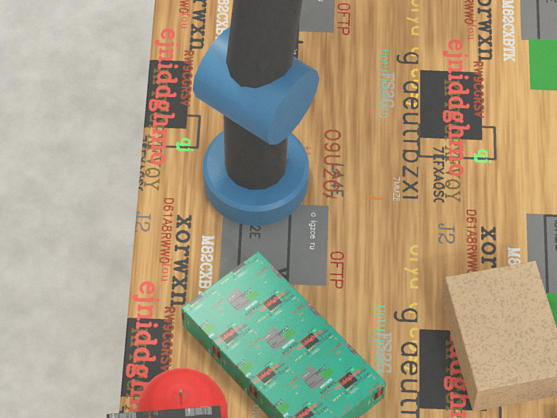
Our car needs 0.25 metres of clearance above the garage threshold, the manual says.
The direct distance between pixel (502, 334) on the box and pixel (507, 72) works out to 0.32 metres.
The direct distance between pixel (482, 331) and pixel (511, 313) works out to 0.03 metres.
